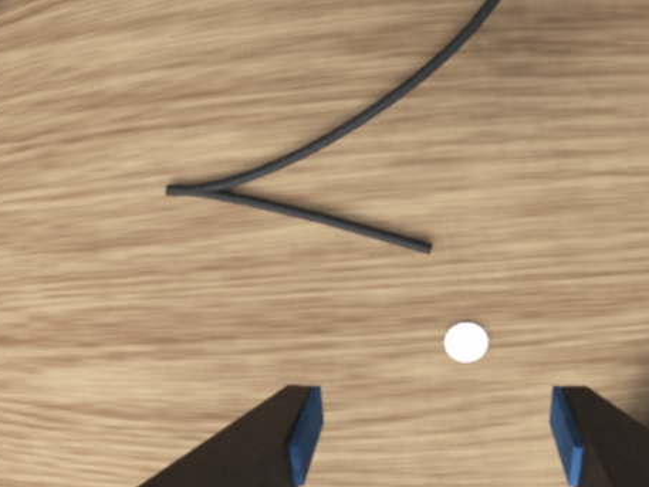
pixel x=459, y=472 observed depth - 11 in
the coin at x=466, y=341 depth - 10 in
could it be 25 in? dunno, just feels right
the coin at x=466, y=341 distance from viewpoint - 10 in
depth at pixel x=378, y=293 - 10 in
